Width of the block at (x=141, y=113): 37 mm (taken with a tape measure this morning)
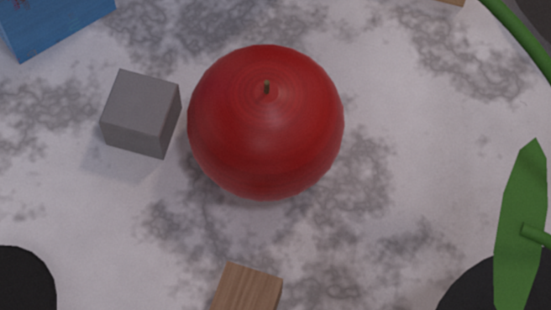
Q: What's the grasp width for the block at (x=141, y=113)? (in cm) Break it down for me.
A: Actual span = 3.7 cm (given)
No estimate is needed, so the answer is 3.7 cm.
